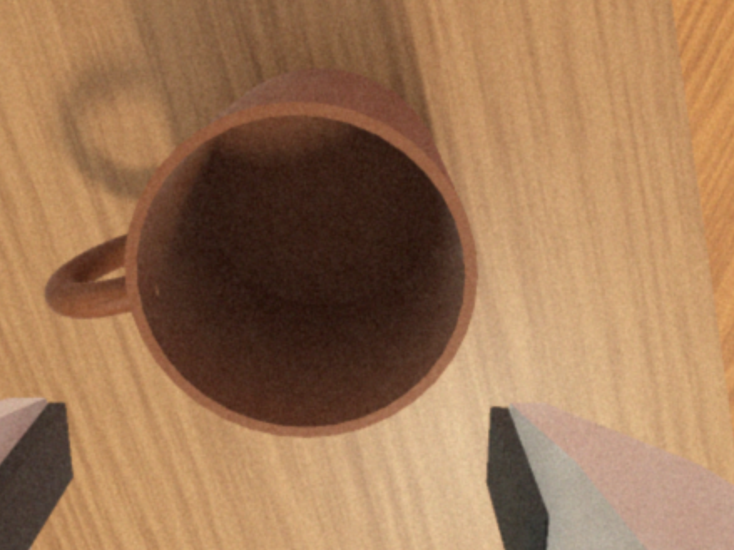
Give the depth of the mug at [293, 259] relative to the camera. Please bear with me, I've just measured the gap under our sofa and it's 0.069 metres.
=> 0.293 metres
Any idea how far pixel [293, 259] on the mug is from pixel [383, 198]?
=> 0.039 metres
